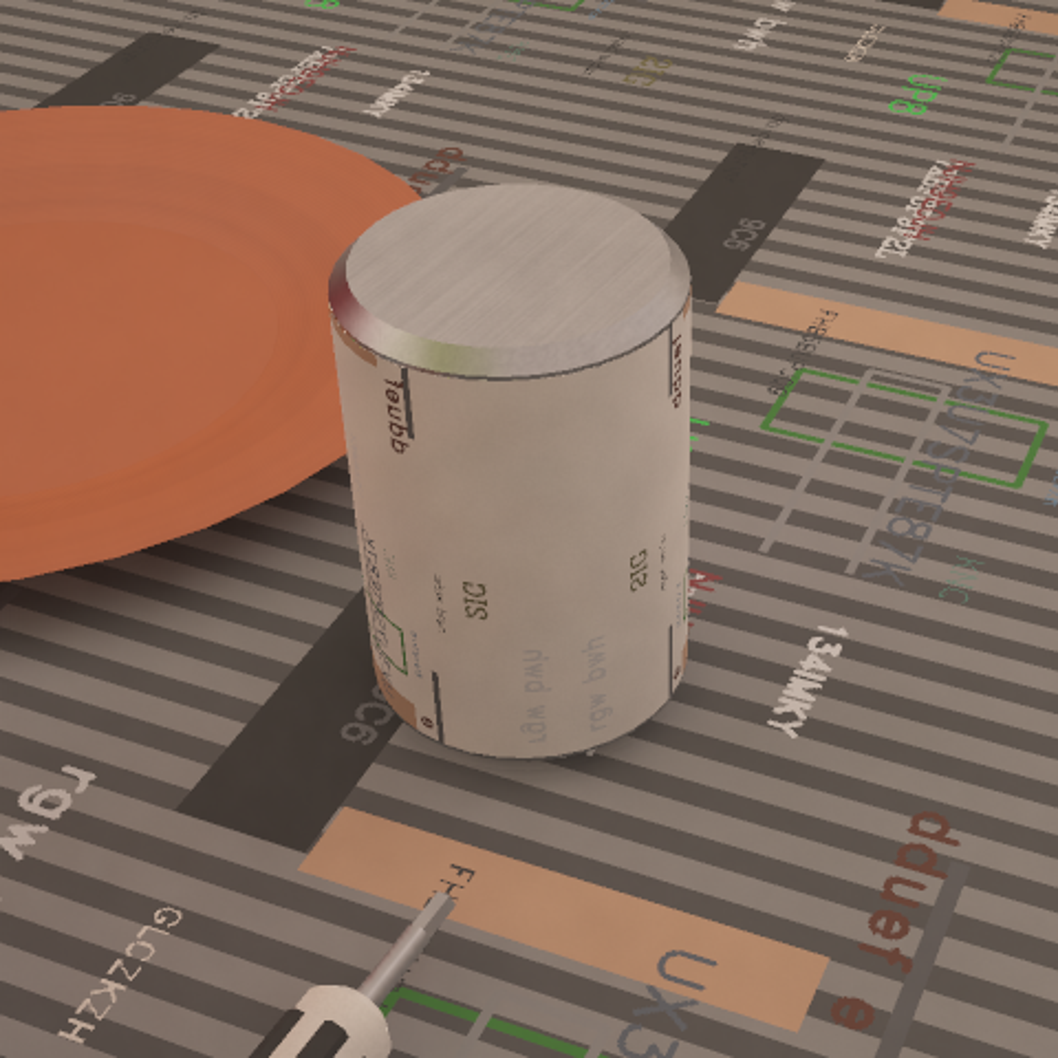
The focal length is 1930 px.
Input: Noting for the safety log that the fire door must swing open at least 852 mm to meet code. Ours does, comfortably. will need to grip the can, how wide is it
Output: 71 mm.
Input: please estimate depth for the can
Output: 379 mm.
